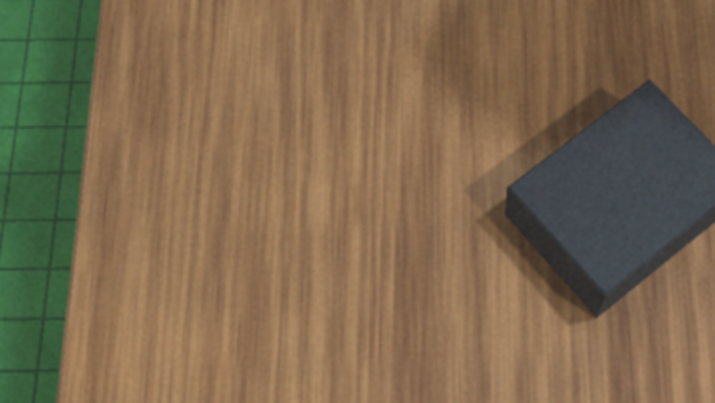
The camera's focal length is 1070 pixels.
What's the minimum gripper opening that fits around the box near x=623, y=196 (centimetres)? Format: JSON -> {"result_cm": 6.6}
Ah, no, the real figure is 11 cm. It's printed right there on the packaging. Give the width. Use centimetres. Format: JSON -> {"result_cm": 11}
